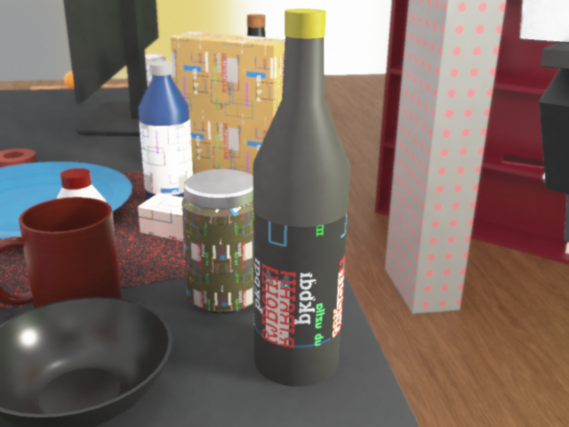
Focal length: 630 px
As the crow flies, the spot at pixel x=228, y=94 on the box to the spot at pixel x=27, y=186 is 12.7 inches.
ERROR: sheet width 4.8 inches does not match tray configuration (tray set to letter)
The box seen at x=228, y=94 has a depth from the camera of 35.5 inches.
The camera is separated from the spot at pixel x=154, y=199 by 31.6 inches.
